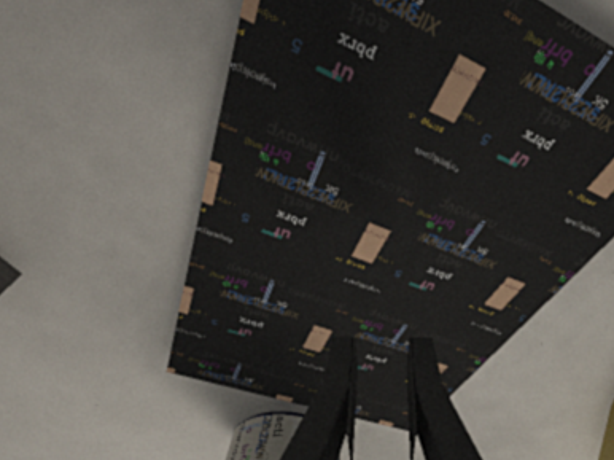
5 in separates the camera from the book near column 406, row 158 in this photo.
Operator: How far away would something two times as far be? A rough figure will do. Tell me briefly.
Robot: That would be 10 in.
